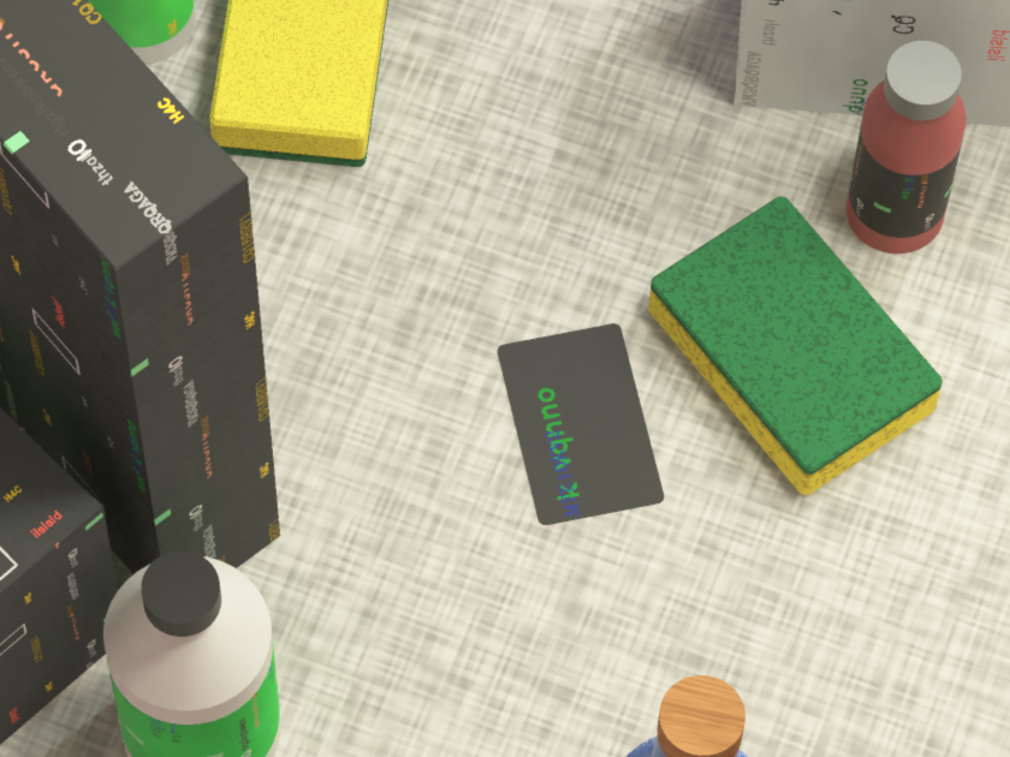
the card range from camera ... 173 centimeters.
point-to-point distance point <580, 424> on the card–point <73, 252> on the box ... 35 centimeters.
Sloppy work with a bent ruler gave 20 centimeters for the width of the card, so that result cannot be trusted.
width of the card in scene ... 5 centimeters.
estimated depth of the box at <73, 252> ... 146 centimeters.
